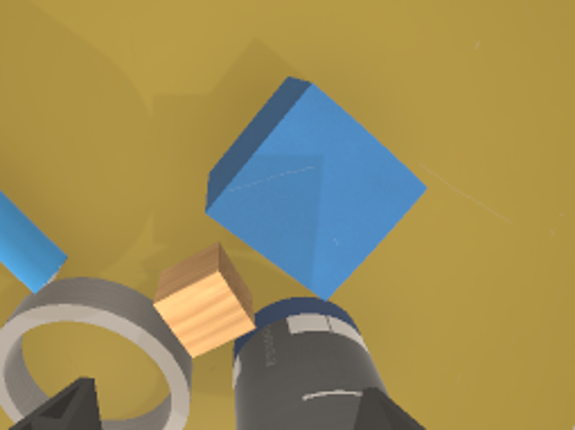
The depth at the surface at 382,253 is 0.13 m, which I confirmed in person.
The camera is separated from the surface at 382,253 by 0.13 m.
